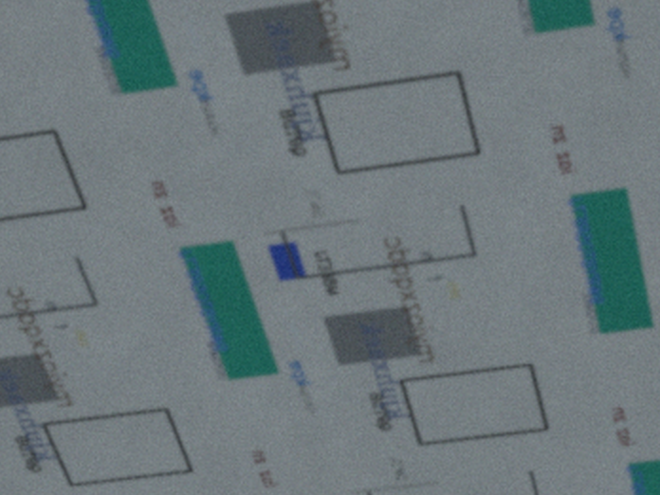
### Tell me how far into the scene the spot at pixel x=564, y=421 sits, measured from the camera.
The depth is 354 mm.

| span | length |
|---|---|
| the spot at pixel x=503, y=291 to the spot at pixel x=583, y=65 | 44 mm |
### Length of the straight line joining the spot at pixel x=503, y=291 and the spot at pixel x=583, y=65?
No need to estimate: it's 44 mm.

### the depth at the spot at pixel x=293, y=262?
The camera is 337 mm from the spot at pixel x=293, y=262.

